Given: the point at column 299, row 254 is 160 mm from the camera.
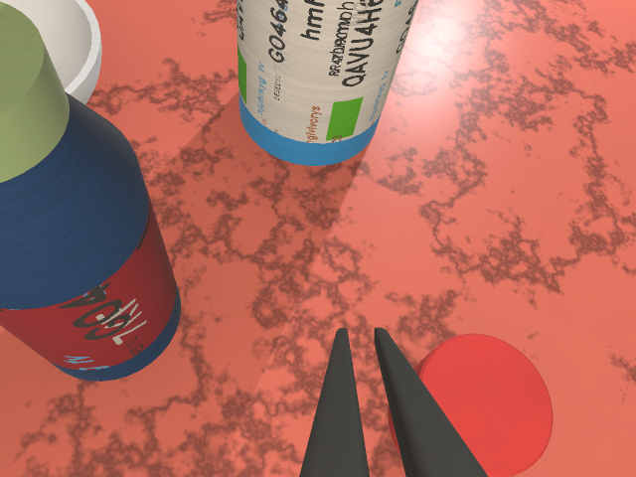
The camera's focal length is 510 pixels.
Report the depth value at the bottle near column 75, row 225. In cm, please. The camera is 7.9cm from the bottle near column 75, row 225.
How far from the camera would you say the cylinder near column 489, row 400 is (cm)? Depth: 11.6cm.
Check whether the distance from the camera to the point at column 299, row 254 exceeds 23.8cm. No
